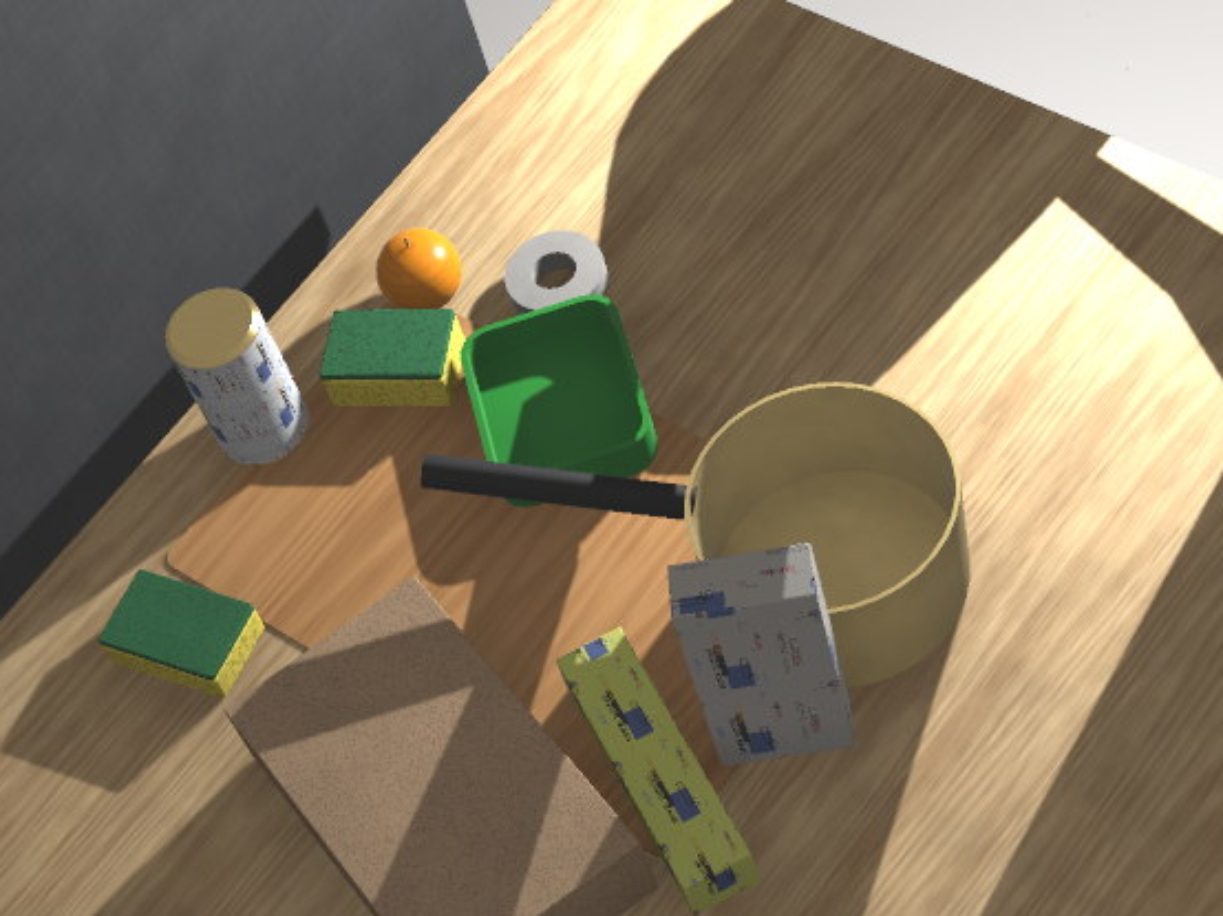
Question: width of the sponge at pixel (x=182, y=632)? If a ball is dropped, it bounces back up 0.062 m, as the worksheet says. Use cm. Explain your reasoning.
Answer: Depth ~ 187.8 cm
Opposite edges: (165, 679), (196, 587)
Apparent size = sqrt((196 - 165)**2 + (679 - 587)**2) = 97 px
Focal length ~ 2830 px
Actual size = depth * apparent size / focal length = 187.8 * 97 / 2830 = 6.4 cm
